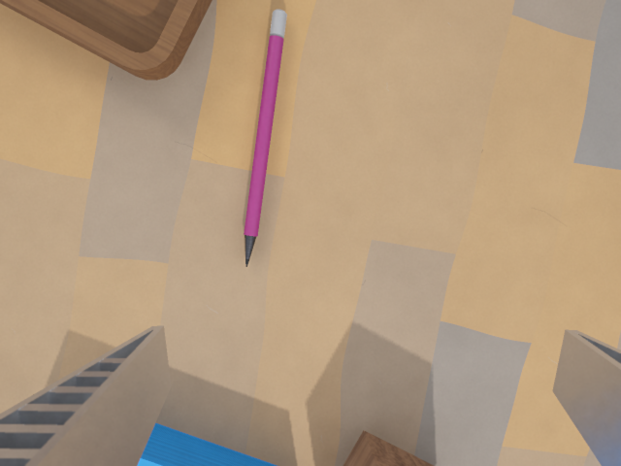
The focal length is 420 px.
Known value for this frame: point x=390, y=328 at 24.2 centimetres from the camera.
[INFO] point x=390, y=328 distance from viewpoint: 24.2 centimetres
